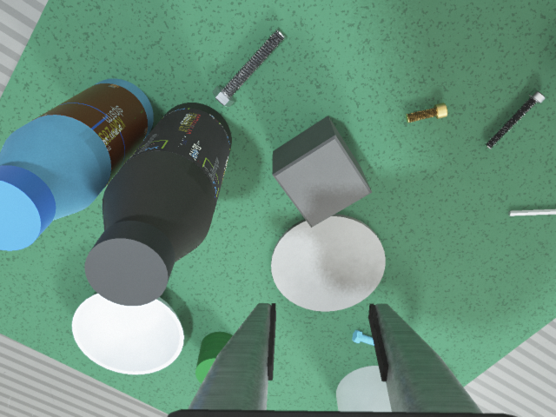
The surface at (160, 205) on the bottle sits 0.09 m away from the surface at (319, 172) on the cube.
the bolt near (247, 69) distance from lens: 0.218 m
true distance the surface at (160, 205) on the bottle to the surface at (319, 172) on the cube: 0.09 m
